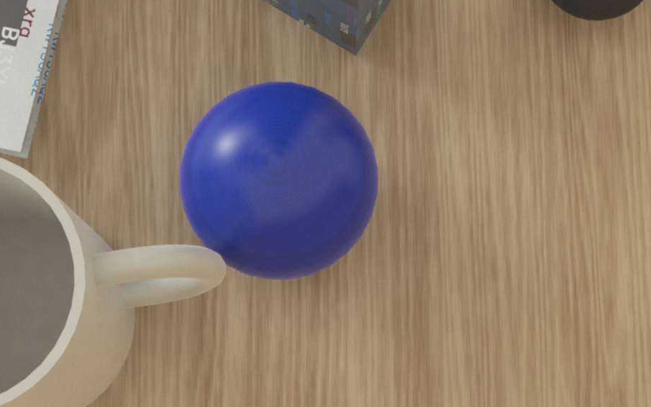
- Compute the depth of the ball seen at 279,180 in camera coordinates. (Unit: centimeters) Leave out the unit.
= 50.2
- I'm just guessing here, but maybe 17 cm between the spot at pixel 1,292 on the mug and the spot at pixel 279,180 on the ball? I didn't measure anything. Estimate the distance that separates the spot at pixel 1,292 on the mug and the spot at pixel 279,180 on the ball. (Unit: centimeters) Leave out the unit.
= 12.1
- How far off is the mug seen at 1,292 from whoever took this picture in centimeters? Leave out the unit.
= 55.9
